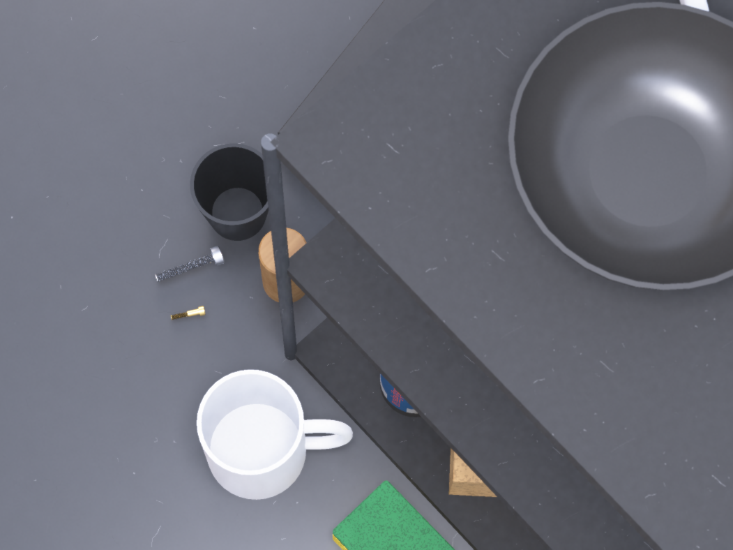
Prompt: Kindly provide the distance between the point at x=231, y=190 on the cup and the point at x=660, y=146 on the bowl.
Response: ~58 centimetres

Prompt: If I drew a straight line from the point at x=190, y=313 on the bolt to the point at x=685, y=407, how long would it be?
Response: ~61 centimetres

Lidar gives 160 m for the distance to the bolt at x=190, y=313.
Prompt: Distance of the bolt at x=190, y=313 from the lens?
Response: I think there's been a mix-up: it looks like 157 centimetres, not 160 m.

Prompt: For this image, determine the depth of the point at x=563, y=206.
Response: ~107 centimetres

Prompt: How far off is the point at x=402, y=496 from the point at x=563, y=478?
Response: ~25 centimetres

